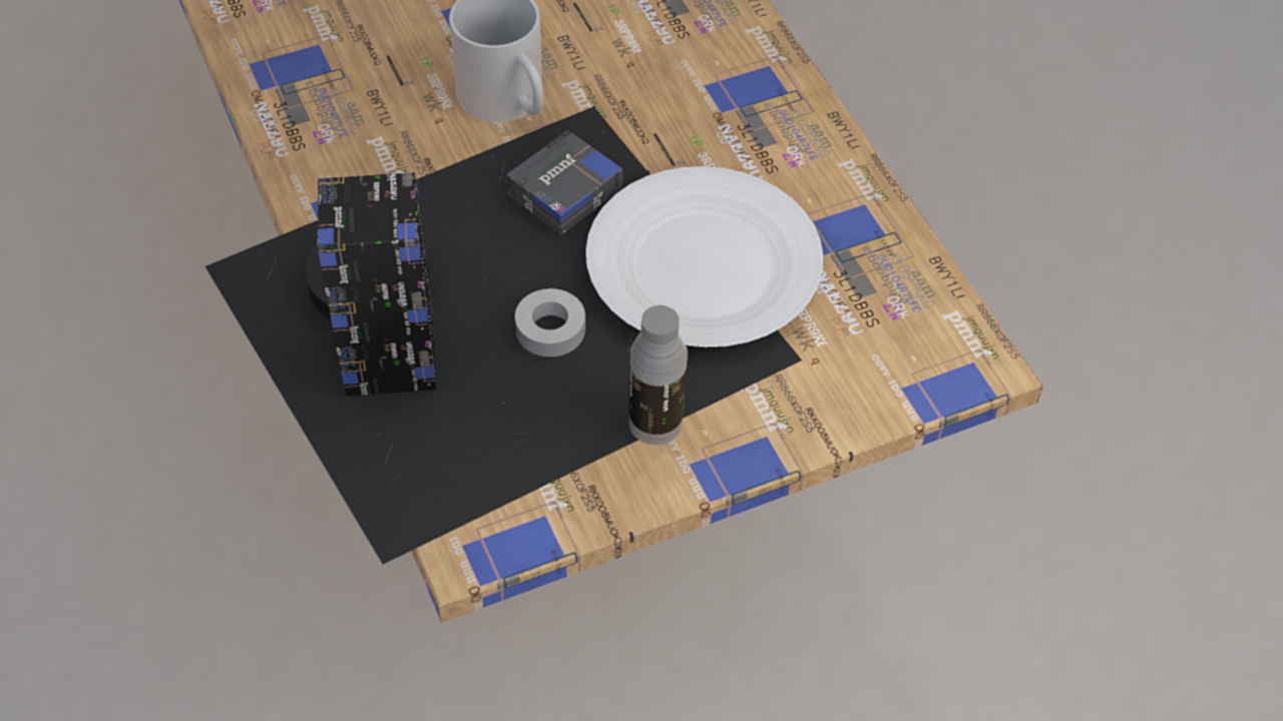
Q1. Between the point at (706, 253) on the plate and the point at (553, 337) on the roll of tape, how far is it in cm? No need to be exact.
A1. About 18 cm.

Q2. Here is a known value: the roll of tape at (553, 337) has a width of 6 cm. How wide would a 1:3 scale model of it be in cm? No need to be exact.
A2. It works out to 2 cm.

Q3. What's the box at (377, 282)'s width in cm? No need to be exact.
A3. 8 cm wide.

